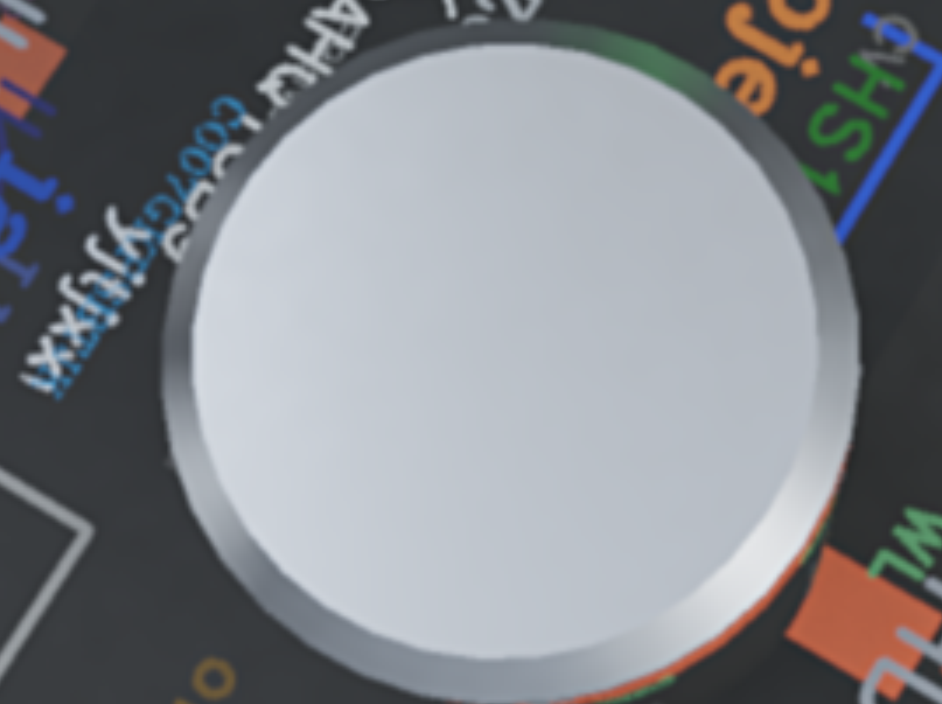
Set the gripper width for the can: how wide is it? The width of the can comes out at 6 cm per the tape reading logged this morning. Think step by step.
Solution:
Physical size ≈ 6.0 cm (given)
No estimate is needed, so the answer is 6.0 cm.
